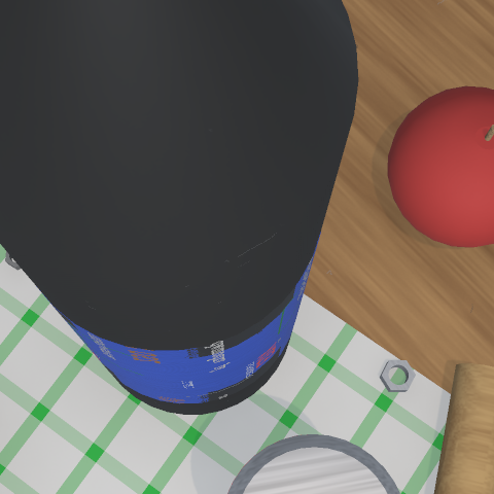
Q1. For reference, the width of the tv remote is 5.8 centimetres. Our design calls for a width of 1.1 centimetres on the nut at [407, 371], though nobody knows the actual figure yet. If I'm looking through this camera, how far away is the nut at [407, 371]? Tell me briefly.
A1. Approximately 39.8 centimetres.

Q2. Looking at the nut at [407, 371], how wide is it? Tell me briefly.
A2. roughly 1.5 centimetres

